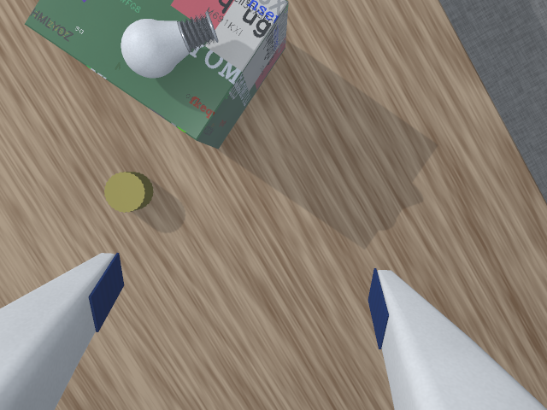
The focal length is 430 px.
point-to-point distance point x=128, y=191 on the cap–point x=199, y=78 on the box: 12.1 centimeters.
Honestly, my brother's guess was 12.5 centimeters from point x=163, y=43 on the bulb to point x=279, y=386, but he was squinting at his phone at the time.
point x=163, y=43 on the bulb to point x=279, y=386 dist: 28.2 centimeters.
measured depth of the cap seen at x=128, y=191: 32.6 centimeters.
